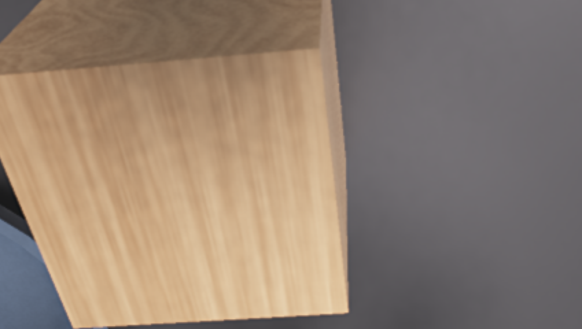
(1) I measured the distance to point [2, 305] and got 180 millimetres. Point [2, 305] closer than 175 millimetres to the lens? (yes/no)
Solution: No.
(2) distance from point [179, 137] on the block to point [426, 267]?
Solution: It comes to 92 millimetres.
